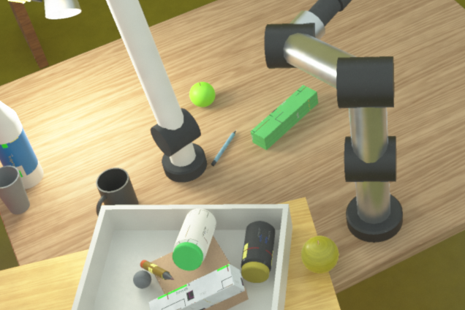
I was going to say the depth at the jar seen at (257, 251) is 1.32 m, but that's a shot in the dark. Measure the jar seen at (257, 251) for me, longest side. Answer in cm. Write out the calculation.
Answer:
Distance from the camera ≈ 177.3 cm
Edges: (253, 282), (262, 221)
Apparent size = √((262 − 253)² + (282 − 221)²) = 62 px
Focal length ≈ 880 px
Physical size = distance from the camera × apparent size / focal length = 177.3 × 62 / 880 = 12.5 cm
